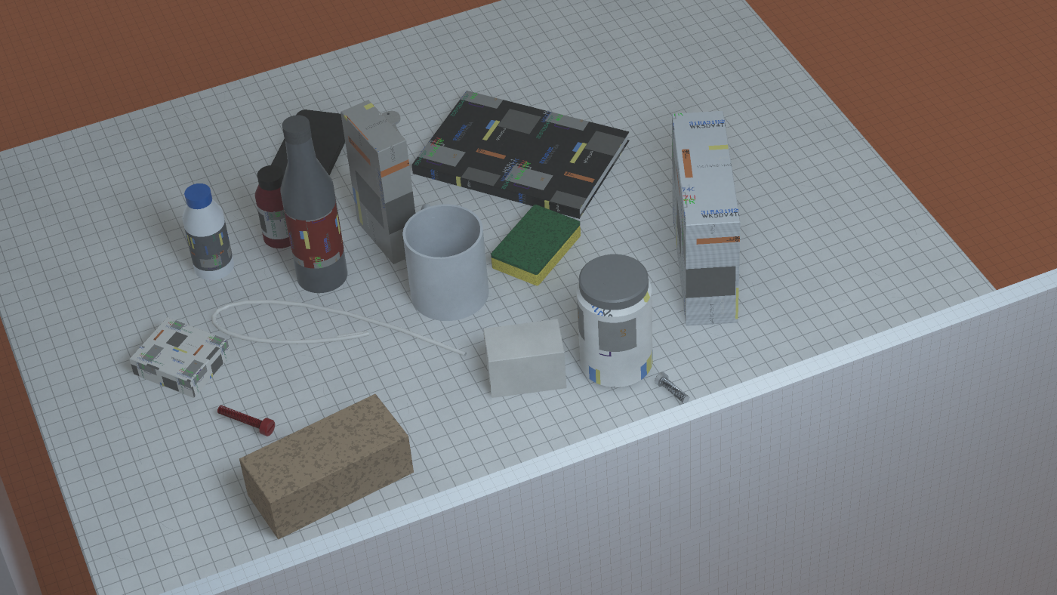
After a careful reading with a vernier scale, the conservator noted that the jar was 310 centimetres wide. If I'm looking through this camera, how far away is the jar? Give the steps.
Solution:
310 centimetres can't be right, so I'll go by the picture.
Physical size ≈ 7.8 cm
Opposite edges: (578, 321), (652, 320)
Size in pixels = √((652 - 578)² + (321 - 320)²) = 74 px
Focal length ≈ 2050 px
Depth = focal length × physical size / size in pixels = 2050 × 7.8 / 74 = 216.1 cm
